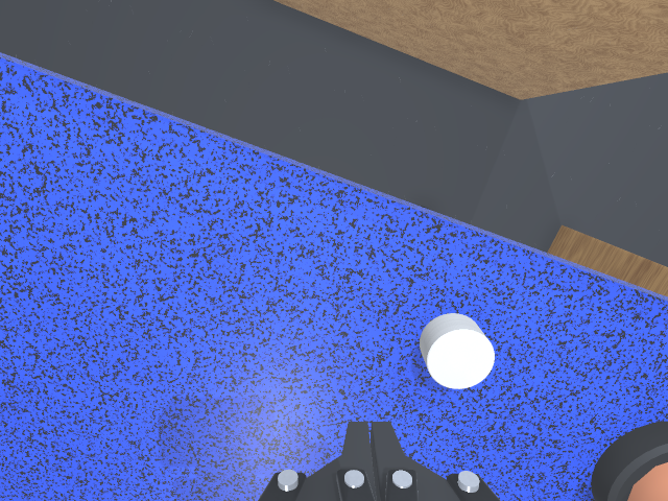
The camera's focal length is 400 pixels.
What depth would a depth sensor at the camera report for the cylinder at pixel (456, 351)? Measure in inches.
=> 8.9 inches
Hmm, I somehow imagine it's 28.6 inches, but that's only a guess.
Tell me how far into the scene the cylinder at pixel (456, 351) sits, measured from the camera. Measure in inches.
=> 8.9 inches
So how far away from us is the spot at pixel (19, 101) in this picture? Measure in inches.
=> 8.3 inches
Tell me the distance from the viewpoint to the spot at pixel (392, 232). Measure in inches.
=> 9 inches
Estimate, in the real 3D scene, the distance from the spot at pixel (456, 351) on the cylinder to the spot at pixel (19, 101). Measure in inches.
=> 10.7 inches
